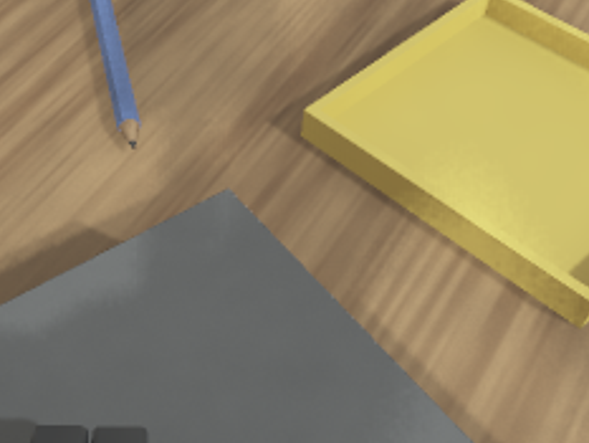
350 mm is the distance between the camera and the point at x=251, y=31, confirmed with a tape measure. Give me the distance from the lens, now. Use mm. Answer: According to the information above, 350 millimeters.
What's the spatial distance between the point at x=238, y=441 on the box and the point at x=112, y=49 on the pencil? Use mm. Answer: I get 197 millimeters.
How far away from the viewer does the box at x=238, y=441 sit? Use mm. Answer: 176 millimeters.
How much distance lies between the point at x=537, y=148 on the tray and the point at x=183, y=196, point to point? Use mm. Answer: I get 125 millimeters.
